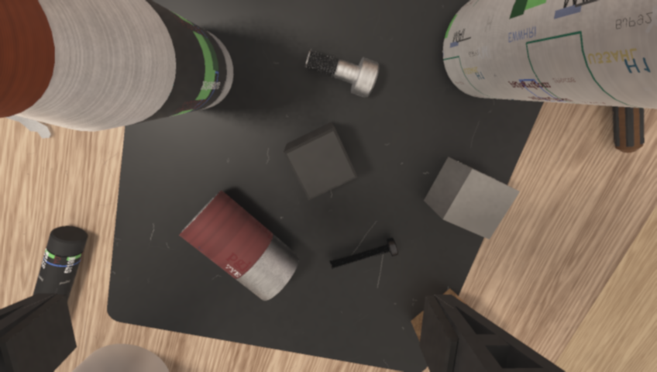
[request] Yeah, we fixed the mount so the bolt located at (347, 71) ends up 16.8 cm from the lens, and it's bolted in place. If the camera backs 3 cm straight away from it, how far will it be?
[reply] 19.8 cm
